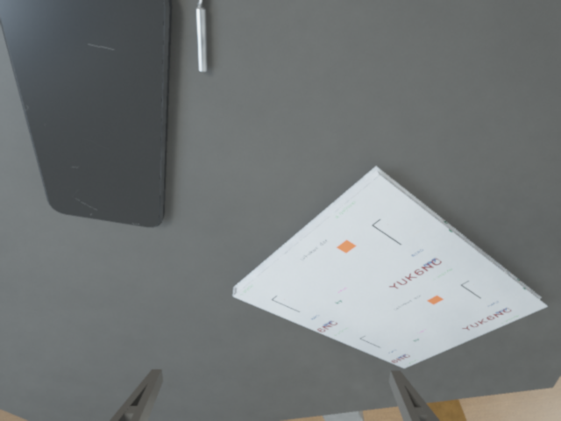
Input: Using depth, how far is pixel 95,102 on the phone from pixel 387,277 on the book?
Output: 237 mm
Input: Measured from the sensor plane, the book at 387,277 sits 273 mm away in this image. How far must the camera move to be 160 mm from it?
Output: 113 mm
